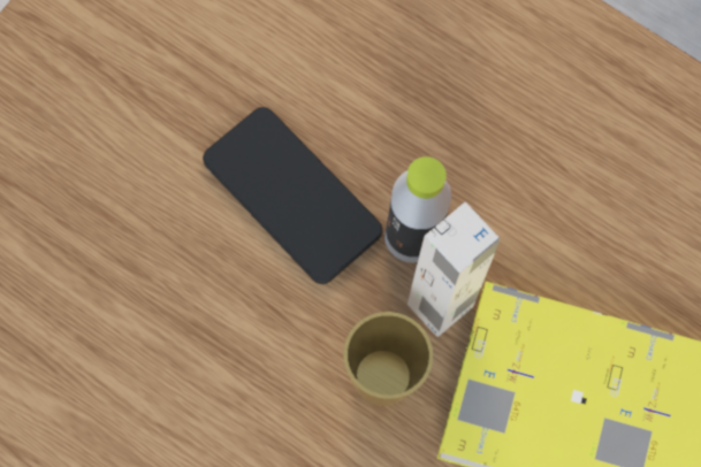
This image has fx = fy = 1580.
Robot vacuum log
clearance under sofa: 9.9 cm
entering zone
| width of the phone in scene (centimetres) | 7.7 |
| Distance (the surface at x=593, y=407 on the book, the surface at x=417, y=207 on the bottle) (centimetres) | 22.4 |
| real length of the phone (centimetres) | 16 |
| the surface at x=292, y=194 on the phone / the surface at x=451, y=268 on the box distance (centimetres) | 23.7 |
